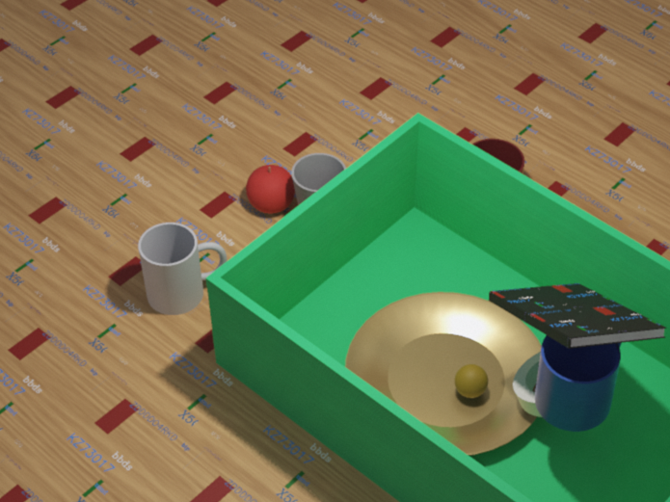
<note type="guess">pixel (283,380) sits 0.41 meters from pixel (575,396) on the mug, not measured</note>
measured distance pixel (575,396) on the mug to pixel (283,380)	0.36 meters
